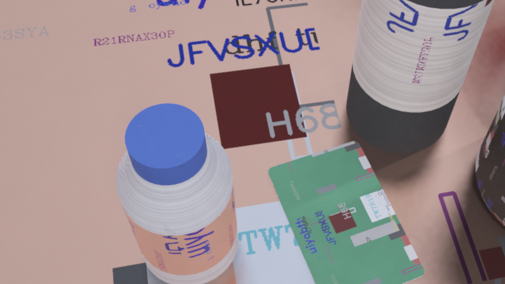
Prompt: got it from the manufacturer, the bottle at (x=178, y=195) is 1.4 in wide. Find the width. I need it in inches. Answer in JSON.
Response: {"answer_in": 1.4}

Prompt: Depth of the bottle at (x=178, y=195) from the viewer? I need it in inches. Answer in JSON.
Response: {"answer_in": 8.5}

